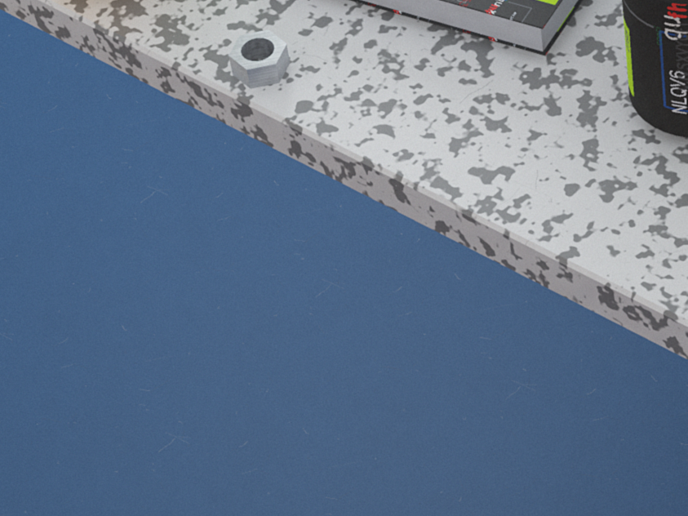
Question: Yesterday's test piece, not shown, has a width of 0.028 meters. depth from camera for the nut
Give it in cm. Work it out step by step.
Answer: True size: about 2.9 cm
Endpoints: (230, 64), (287, 53)
Size in the image = sqrt((287 - 230)^2 + (64 - 53)^2) = 58 px
Focal length: about 3130 px
Depth = focal length * true size / size in the image = 3130 * 2.9 / 58 = 156.5 cm
